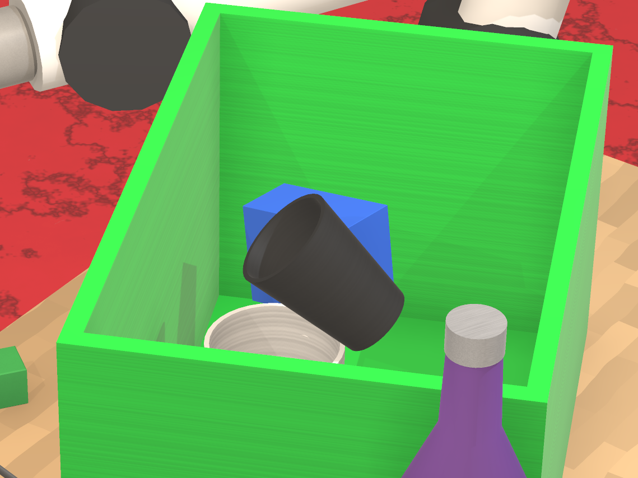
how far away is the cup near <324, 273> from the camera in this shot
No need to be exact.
around 1.6 m
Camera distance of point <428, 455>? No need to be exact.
around 1.4 m
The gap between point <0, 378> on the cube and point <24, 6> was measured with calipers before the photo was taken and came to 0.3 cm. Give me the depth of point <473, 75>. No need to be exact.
around 1.8 m
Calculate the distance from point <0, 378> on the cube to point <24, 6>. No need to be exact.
I think there's been a mix-up: it looks like 0.3 m, not 0.3 cm.
